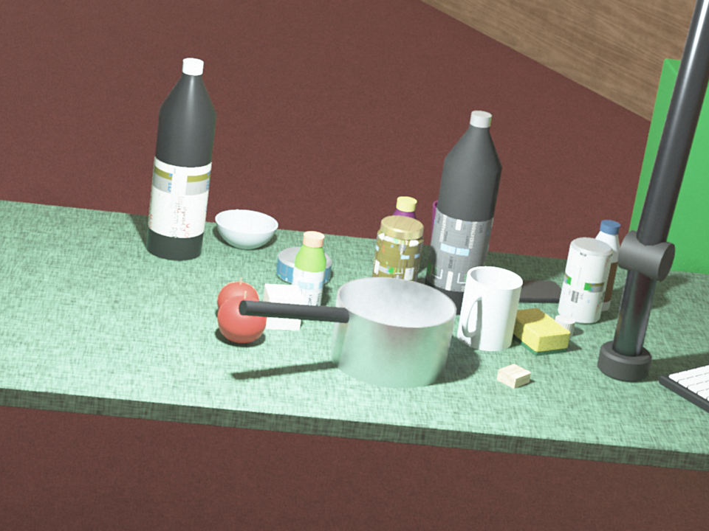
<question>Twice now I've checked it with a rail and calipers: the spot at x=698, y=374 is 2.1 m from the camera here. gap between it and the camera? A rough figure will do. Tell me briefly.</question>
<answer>Along the camera's viewing axis, the spot at x=698, y=374 is 2.1 m out.</answer>
